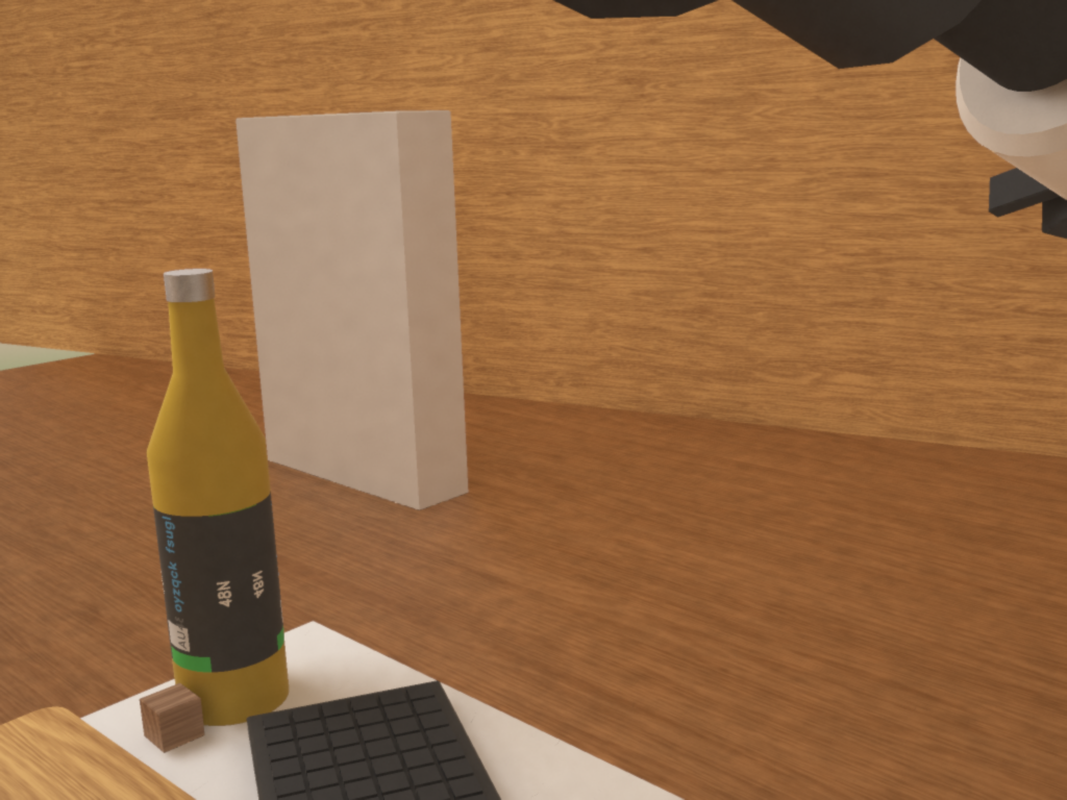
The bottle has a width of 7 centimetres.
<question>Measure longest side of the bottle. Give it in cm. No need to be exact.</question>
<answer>~29 centimetres</answer>
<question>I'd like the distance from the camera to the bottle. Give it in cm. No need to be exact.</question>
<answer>~66 centimetres</answer>
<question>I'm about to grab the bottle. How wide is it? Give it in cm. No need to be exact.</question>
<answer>7 centimetres</answer>
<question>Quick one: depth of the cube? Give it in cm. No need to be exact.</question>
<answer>~67 centimetres</answer>
